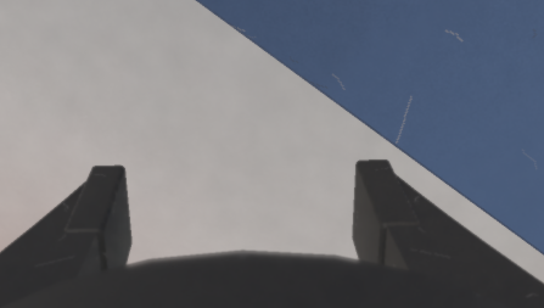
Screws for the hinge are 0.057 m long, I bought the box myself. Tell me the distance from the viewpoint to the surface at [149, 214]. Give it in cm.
152.6 cm
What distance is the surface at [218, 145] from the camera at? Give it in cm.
137 cm
